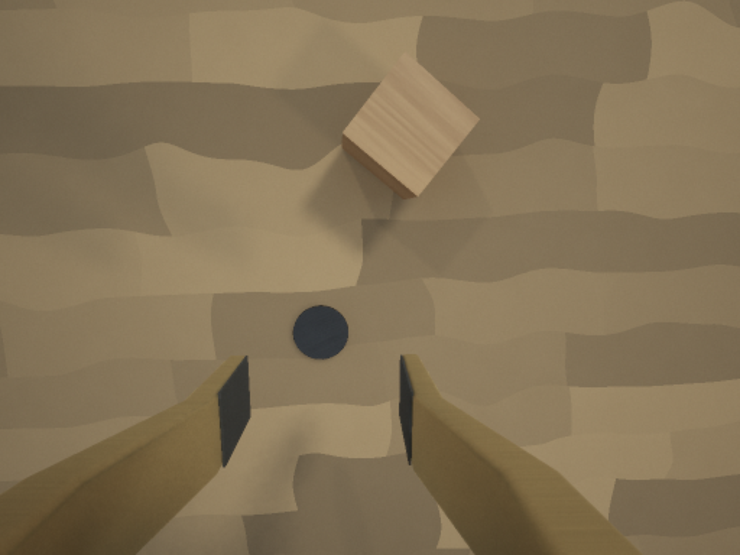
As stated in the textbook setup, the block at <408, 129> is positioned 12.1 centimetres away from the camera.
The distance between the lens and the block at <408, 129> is 12.1 centimetres.
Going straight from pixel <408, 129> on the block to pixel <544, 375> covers 11.3 centimetres.
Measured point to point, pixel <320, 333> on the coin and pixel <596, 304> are 11 centimetres apart.
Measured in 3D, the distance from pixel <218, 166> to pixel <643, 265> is 16.7 centimetres.
